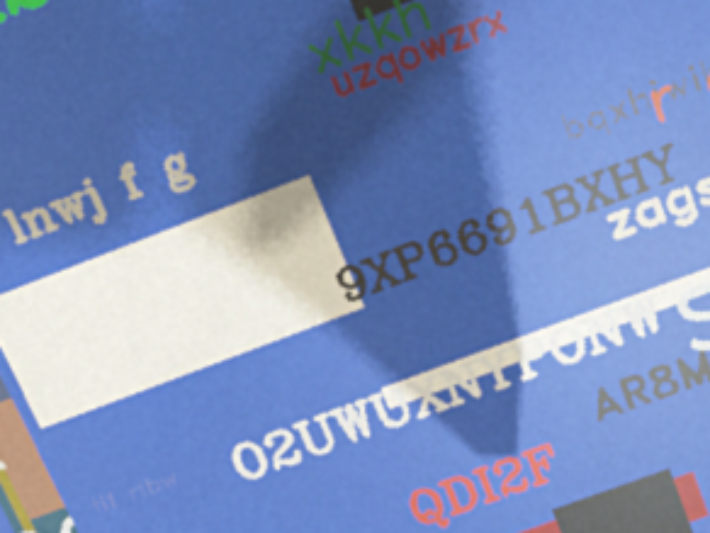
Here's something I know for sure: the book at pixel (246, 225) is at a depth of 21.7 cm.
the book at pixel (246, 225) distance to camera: 21.7 cm
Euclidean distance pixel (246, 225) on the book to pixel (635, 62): 6.4 cm
